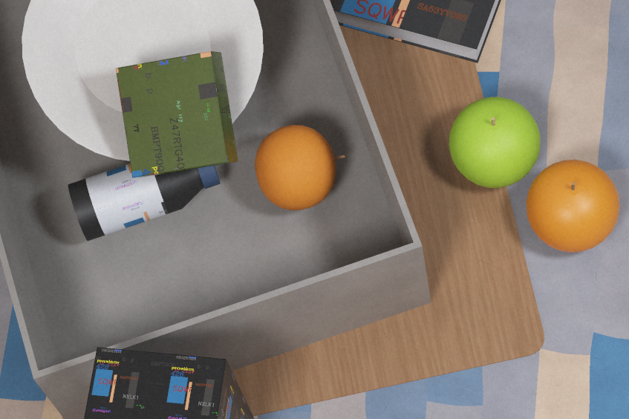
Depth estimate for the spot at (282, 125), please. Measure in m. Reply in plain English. 1.63m, roughly.
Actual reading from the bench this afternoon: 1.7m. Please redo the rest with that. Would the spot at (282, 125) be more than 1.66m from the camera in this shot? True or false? True.
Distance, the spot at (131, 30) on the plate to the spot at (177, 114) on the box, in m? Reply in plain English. 0.11m
